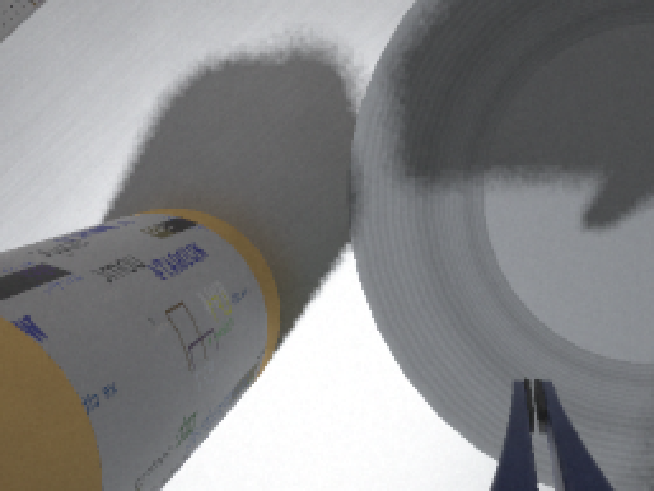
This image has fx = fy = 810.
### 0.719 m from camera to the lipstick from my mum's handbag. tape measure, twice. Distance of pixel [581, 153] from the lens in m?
About 0.234 m

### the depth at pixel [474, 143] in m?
About 0.238 m

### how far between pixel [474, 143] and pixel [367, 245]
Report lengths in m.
About 0.044 m

